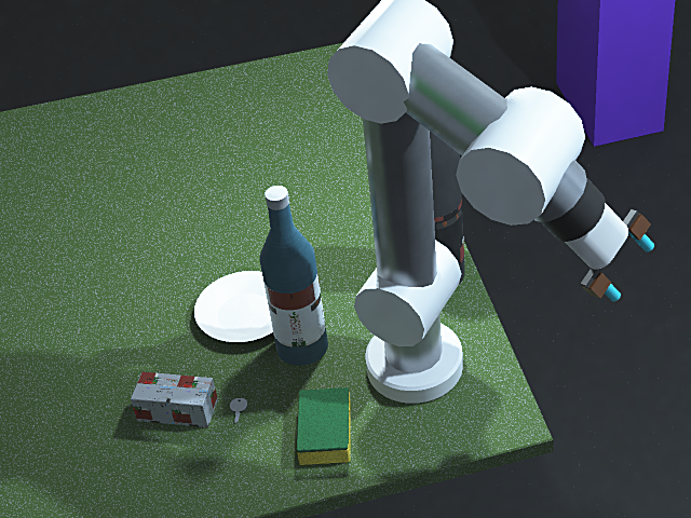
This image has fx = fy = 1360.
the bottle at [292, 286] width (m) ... 0.07
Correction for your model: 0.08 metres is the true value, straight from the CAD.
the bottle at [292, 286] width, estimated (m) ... 0.08
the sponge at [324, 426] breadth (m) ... 0.08
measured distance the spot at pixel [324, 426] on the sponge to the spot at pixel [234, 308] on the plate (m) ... 0.34
